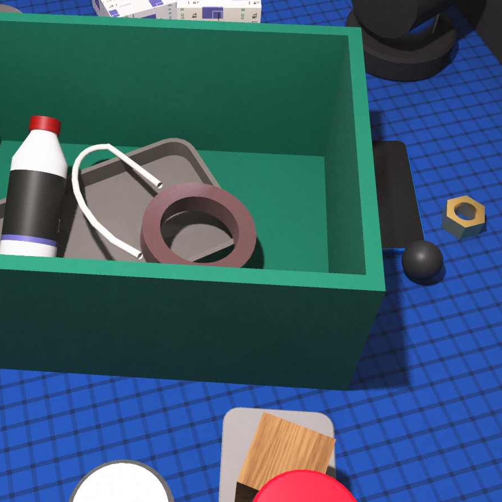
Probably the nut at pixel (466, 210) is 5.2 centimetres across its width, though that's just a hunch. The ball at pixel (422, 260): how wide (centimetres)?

About 3.9 centimetres.

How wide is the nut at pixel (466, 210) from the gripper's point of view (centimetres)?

About 4.3 centimetres.

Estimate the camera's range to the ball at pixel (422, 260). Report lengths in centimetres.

About 68.5 centimetres.

